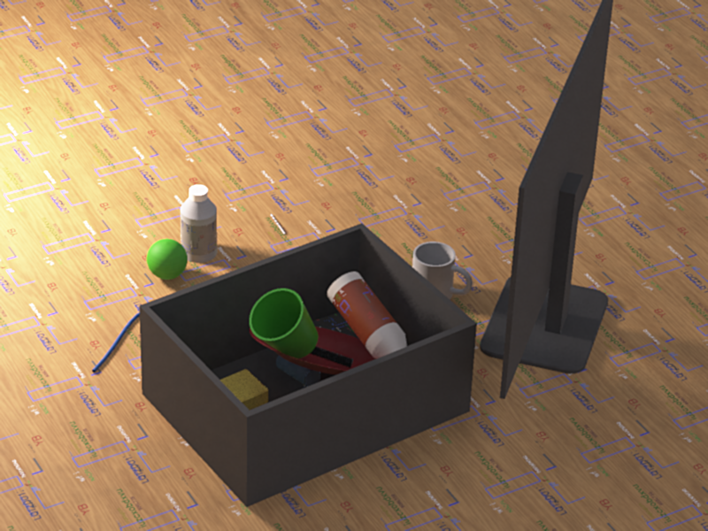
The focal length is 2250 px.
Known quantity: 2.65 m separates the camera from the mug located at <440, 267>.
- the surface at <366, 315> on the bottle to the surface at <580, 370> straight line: 0.27 m
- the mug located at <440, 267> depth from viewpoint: 2.65 m
